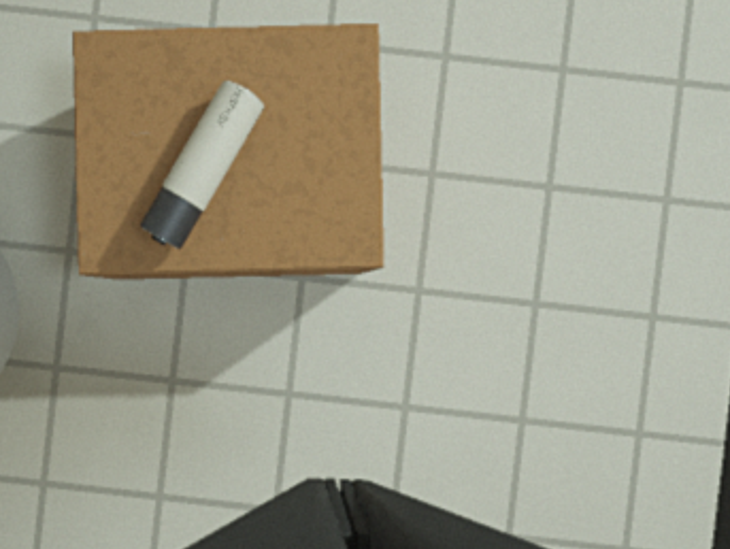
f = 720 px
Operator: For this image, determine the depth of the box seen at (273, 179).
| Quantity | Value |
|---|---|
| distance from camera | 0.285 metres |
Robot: 0.285 metres
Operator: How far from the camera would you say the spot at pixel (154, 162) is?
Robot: 0.279 metres
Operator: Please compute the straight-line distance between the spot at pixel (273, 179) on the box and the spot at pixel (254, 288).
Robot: 0.088 metres
